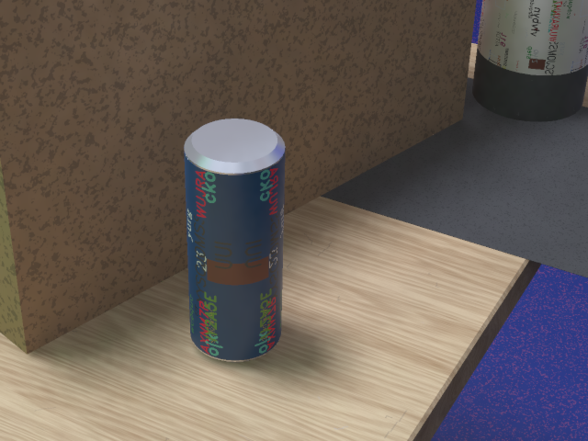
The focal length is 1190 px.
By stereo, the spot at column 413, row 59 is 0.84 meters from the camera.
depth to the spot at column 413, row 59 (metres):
0.84
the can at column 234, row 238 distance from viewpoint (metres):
0.629
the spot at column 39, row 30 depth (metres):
0.594
